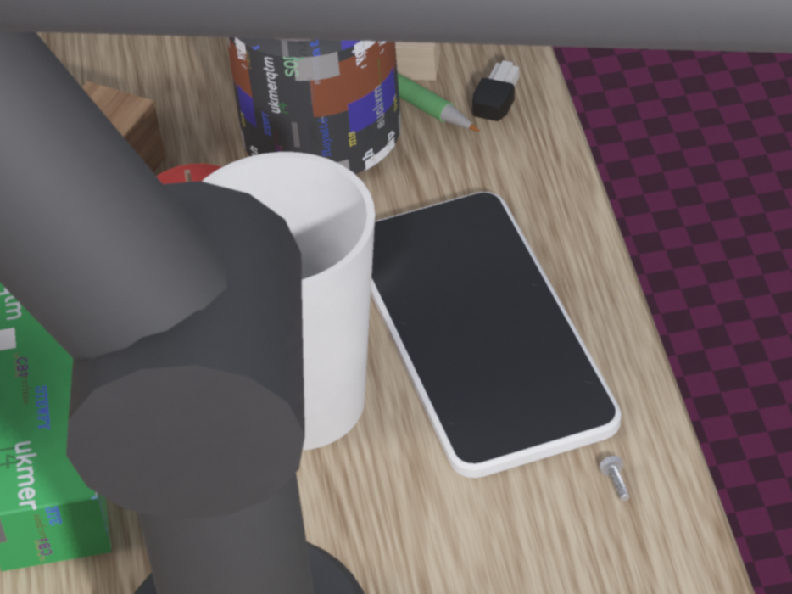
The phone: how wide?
77 mm.
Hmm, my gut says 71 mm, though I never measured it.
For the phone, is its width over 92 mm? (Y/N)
N.
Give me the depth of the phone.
915 mm.
